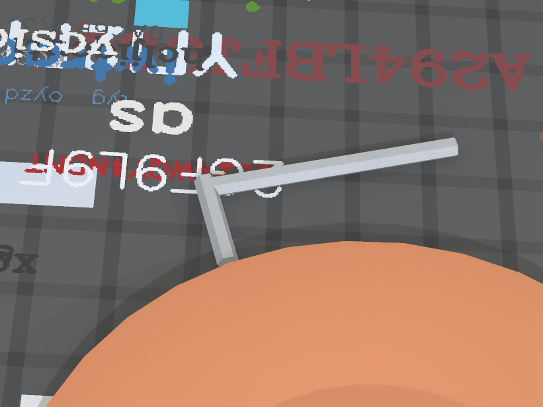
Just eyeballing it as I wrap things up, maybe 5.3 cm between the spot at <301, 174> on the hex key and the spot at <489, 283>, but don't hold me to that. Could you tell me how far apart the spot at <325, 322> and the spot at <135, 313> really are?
About 5.7 cm.
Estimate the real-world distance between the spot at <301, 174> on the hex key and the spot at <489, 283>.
About 7.4 cm.
